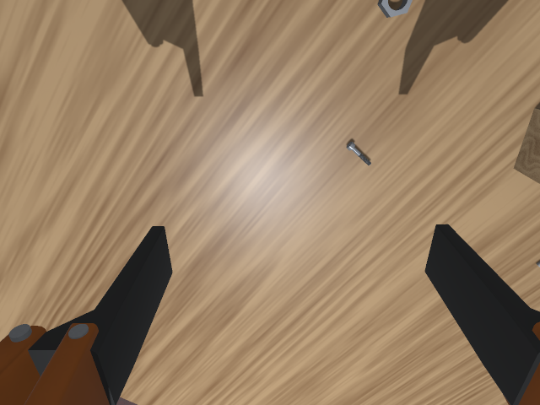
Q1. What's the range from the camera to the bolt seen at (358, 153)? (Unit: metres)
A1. 0.237

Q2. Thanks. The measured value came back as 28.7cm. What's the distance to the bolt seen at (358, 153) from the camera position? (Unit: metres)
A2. 0.287

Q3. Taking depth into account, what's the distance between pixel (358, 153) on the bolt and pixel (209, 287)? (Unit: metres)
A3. 0.205

